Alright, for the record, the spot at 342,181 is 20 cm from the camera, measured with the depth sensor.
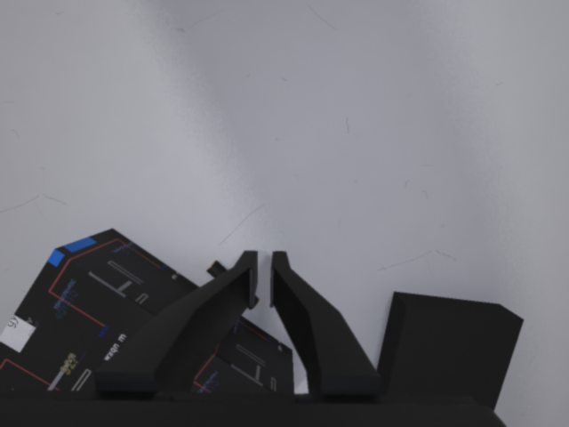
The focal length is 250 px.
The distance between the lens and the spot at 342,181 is 20 cm.
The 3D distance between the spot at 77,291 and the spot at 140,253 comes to 5 cm.
